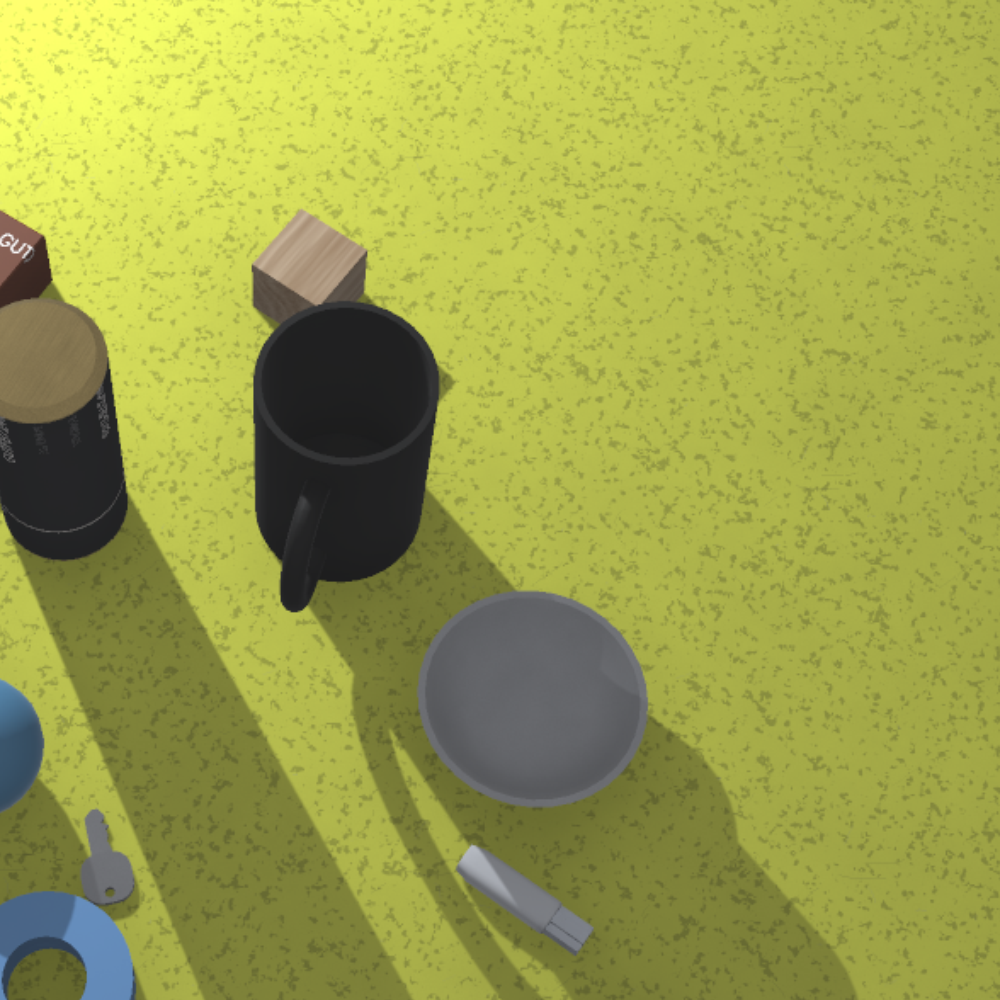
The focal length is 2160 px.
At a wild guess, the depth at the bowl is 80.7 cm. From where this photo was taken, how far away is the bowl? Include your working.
Actual size ≈ 9.0 cm
Edges: (429, 647), (634, 749)
Apparent size = √((634 − 429)² + (749 − 647)²) = 229 px
Depth = focal length × actual size / apparent size = 2160 × 9.0 / 229 = 84.9 cm
